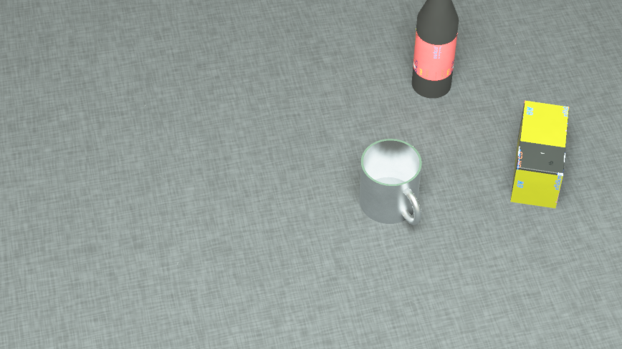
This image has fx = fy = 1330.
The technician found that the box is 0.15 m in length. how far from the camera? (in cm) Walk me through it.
True size ≈ 15.0 cm (from the question)
Opposite edges: (534, 205), (546, 104)
Size in the image = √((546 − 534)² + (205 − 104)²) = 102 px
Distance = focal length × true size / size in the image = 1330 × 15.0 / 102 = 195.6 cm
